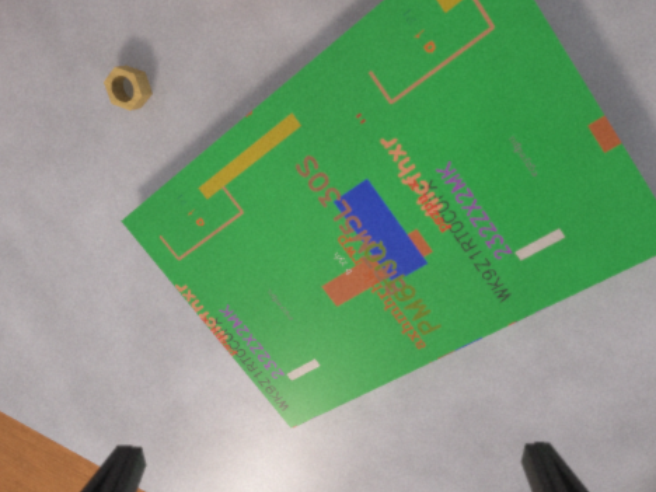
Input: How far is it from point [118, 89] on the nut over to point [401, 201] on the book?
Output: 13 cm.
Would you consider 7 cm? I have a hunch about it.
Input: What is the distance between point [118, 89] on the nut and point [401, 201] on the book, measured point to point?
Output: 13 cm.
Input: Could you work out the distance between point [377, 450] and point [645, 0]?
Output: 23 cm.
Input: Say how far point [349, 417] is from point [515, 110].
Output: 17 cm.
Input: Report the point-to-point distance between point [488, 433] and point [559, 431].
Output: 3 cm.
